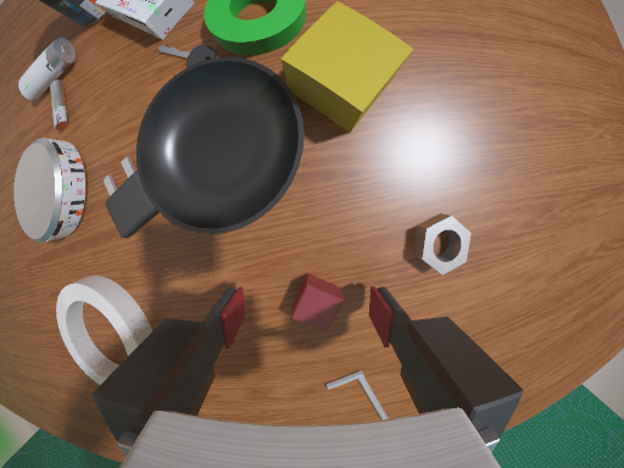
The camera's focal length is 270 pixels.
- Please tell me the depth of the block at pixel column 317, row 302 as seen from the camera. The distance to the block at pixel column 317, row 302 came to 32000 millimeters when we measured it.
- Roughly 151 millimeters. The 32000 millimeters figure must have the wrong number or unit.
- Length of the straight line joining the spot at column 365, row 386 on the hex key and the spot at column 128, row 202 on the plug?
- 215 millimeters
